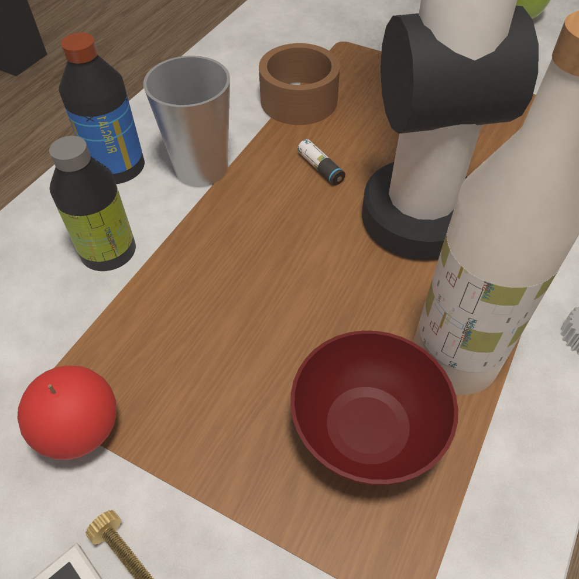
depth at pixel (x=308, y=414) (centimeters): 46
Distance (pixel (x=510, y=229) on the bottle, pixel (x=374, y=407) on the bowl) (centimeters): 20.2
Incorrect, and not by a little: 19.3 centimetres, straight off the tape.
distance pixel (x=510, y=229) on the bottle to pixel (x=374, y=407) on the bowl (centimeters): 19.3
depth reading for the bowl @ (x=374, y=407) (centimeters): 46
